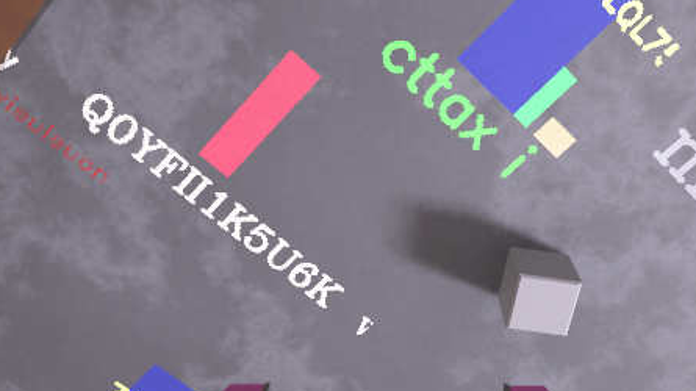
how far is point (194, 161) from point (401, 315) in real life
roughly 7.7 centimeters

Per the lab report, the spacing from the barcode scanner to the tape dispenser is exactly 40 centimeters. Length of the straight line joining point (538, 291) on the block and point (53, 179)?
roughly 14.1 centimeters

